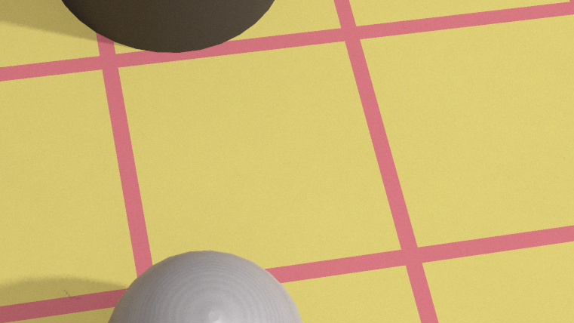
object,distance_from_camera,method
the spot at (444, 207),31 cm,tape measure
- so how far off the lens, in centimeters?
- 31 cm.
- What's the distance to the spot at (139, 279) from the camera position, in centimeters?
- 26.1 cm.
